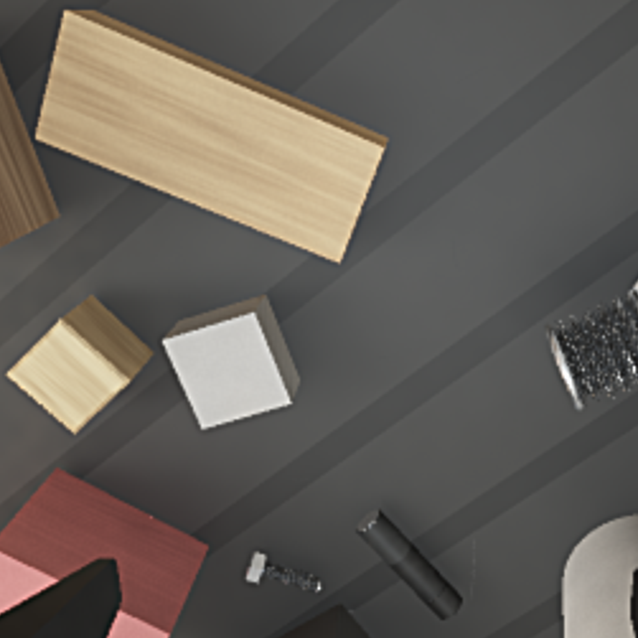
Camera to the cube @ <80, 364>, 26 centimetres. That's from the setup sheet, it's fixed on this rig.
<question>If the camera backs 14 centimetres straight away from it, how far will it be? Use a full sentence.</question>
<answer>It works out to 40 centimetres.</answer>
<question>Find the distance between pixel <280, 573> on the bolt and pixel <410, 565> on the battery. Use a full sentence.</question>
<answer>The vector from pixel <280, 573> on the bolt to pixel <410, 565> on the battery has a length of 4.5 centimetres.</answer>
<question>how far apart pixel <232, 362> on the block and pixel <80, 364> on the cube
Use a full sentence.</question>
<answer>Pixel <232, 362> on the block and pixel <80, 364> on the cube are 4.2 centimetres apart.</answer>
